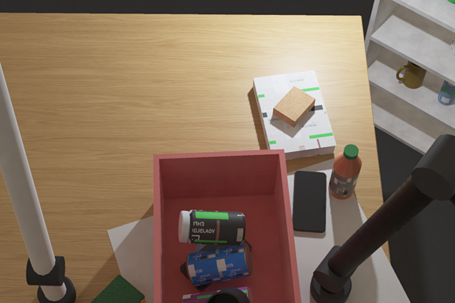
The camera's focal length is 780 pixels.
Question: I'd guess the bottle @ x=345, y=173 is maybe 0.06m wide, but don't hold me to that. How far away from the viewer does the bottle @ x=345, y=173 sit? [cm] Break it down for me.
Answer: Actual span ≈ 5.5 cm
Edges: (332, 168), (358, 175)
Span in the image = √((358 - 332)² + (175 - 168)²) = 27 px
Depth = focal length × actual span / span in the image = 780 × 5.5 / 27 = 158.9 cm
